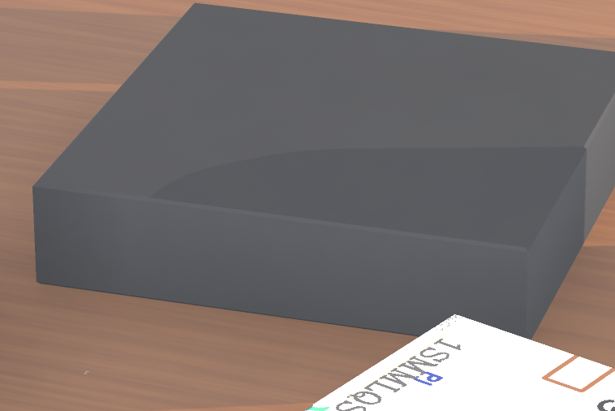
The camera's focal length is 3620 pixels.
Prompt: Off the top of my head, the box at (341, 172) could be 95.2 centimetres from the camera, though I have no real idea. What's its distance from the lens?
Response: Estimated at 94.4 centimetres.

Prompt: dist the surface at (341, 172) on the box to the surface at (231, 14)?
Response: Straight line: 11.1 centimetres.

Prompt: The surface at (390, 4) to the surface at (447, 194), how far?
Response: It's about 20 centimetres.

